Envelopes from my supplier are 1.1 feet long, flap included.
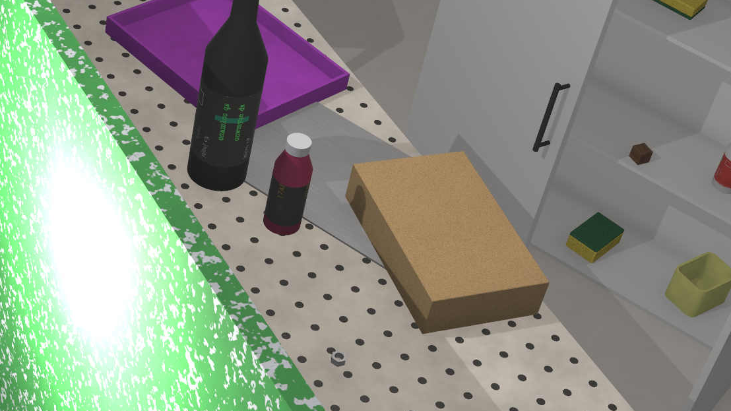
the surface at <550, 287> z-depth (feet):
10.4
